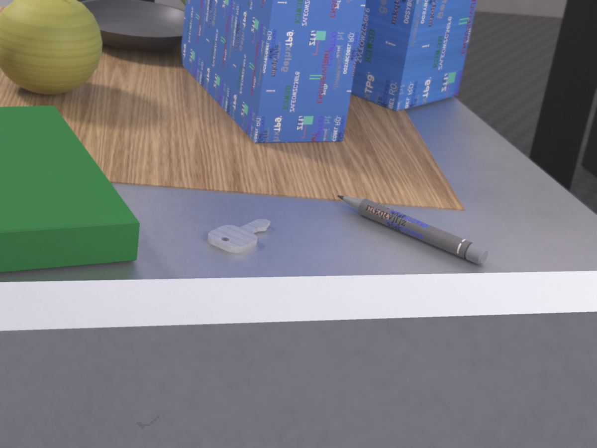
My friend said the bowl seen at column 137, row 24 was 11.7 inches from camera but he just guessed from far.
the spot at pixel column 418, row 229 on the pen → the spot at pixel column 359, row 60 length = 9.1 inches.
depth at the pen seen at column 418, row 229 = 22.5 inches.
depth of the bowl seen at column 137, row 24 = 33.6 inches.
